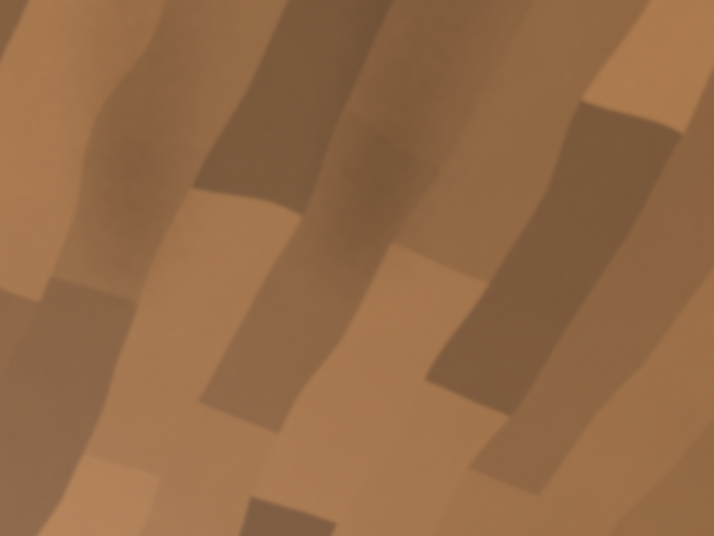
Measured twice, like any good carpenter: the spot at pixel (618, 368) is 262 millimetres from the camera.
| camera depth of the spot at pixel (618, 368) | 262 millimetres |
